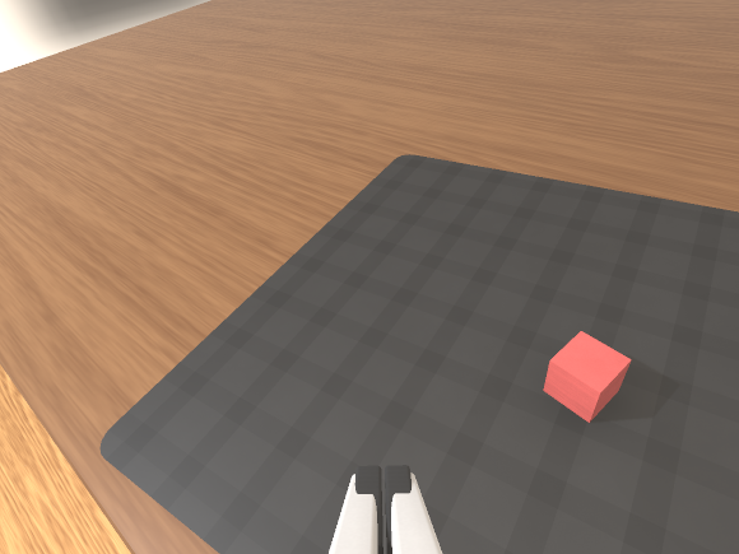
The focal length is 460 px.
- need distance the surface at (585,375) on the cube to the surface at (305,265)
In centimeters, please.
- Approximately 25.4 cm
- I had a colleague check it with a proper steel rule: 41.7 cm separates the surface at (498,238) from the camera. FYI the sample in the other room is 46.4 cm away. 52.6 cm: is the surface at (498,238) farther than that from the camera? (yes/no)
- No
